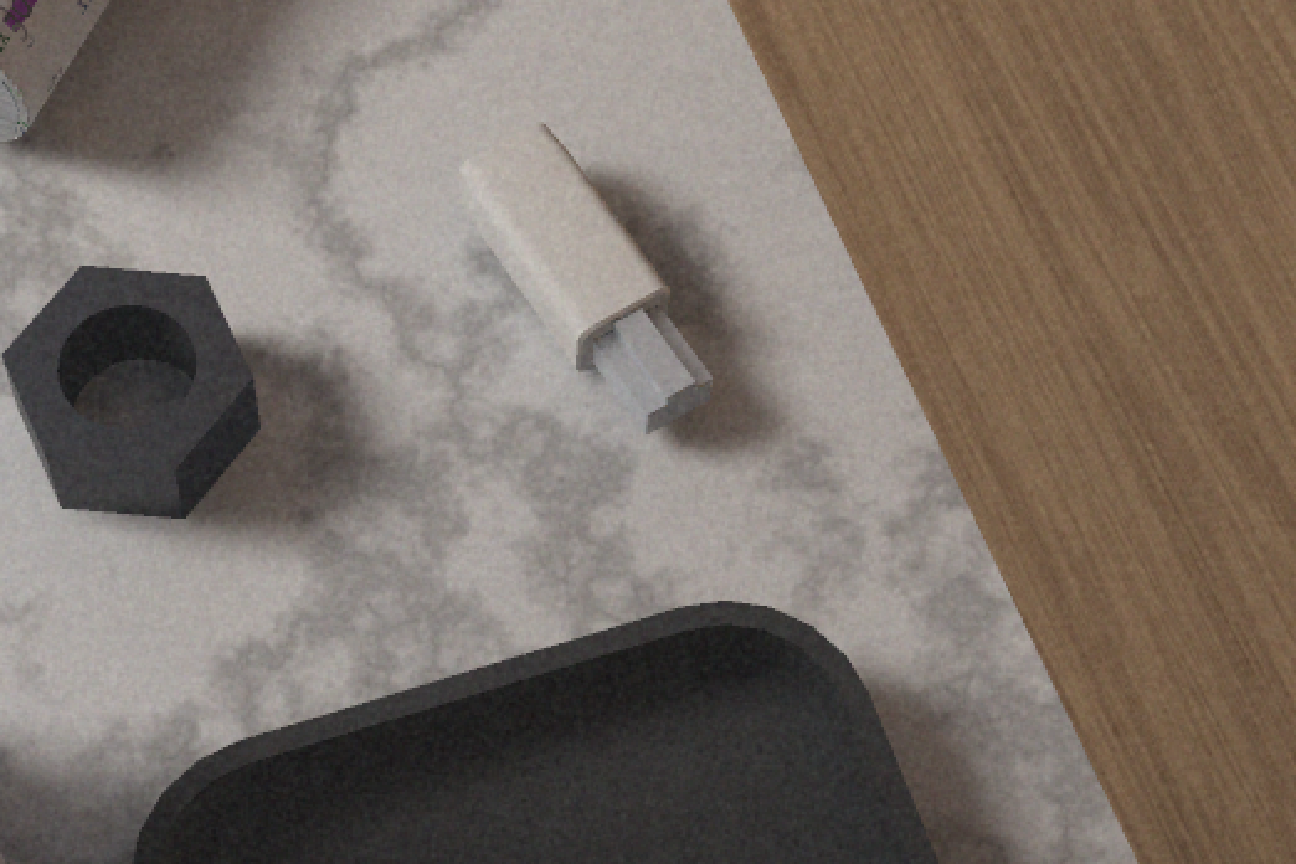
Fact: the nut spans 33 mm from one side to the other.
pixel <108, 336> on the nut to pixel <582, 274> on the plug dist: 72 mm
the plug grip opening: 18 mm
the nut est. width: 33 mm
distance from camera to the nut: 455 mm
